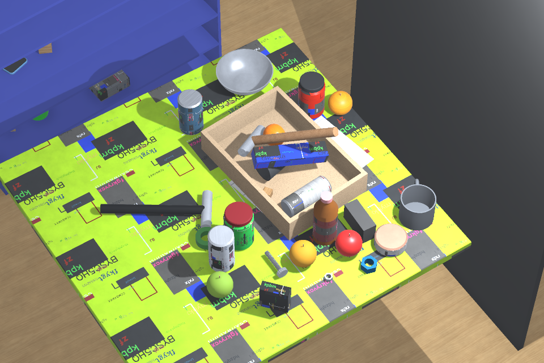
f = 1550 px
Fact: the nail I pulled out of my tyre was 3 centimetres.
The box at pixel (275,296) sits 381 centimetres from the camera.
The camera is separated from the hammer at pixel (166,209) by 402 centimetres.
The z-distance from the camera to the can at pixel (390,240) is 395 centimetres.
